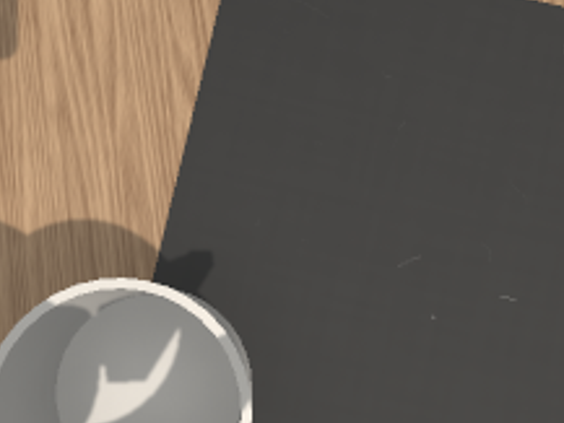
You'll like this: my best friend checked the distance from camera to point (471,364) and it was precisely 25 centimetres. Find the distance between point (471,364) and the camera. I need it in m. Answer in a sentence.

The depth of point (471,364) is 0.25 metres.

